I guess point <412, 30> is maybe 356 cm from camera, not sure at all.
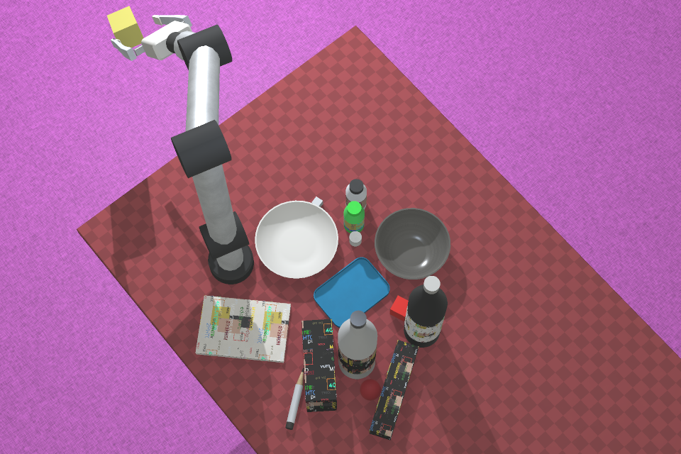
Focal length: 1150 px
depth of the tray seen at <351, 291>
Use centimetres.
242 cm
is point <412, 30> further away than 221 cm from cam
Yes
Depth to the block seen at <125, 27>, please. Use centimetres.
230 cm
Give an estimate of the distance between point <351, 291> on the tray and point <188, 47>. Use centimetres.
65 cm
